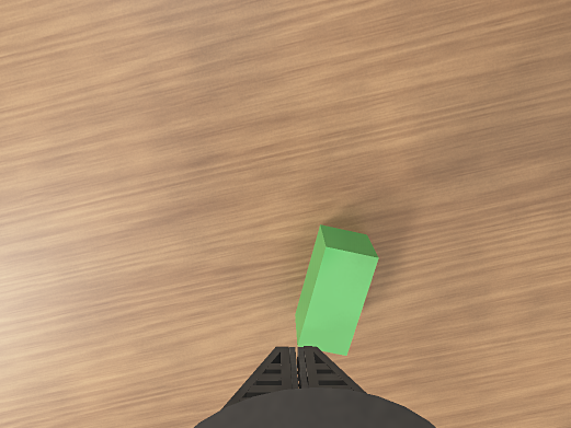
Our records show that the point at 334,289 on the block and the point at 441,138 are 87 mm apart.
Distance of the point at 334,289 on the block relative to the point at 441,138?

It comes to 87 mm.

